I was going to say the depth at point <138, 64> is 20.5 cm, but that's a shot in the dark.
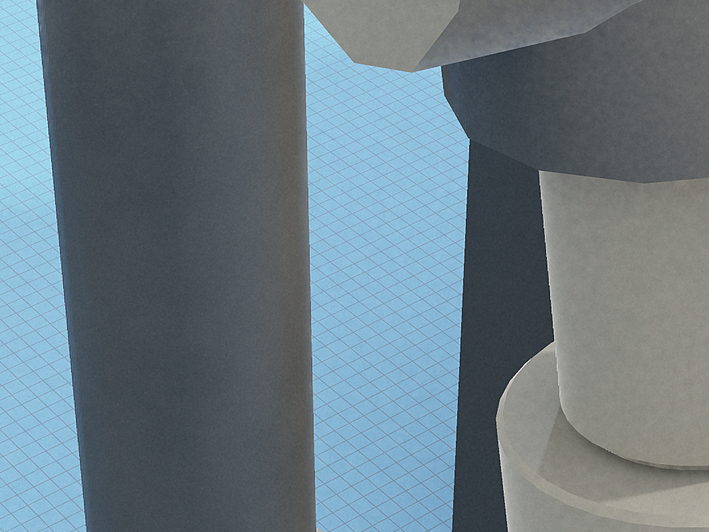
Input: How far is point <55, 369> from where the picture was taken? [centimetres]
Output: 125.7 cm
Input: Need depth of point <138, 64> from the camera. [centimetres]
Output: 70.2 cm
